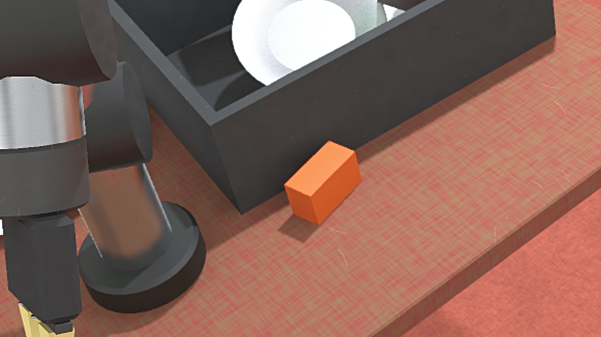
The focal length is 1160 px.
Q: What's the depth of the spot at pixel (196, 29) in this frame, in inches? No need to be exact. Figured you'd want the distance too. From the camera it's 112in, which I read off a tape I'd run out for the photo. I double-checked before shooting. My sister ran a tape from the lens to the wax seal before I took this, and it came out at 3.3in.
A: 112in
